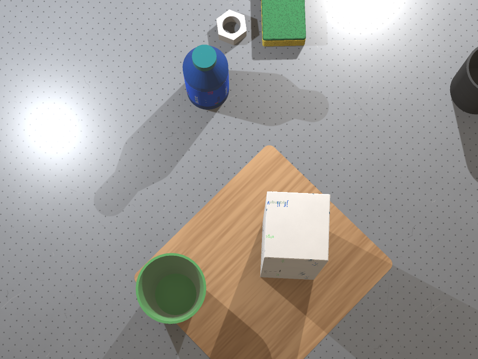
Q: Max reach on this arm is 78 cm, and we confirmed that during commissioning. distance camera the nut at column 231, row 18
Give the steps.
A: Real size ≈ 3.8 cm
Edges: (217, 29), (245, 25)
Size in the image = √((245 - 217)² + (29 - 25)²) = 28 px
Focal length ≈ 930 px
Distance = focal length · real size / size in the image = 930 · 3.8 / 28 = 126.2 cm
